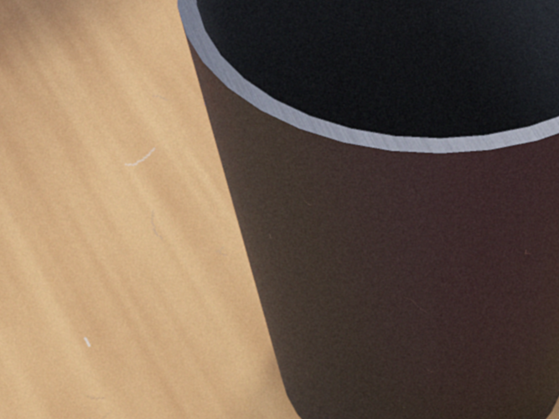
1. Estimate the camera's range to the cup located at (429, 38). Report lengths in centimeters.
The depth is 32.2cm.
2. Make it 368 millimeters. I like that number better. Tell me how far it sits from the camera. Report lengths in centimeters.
Close to 32.2cm.
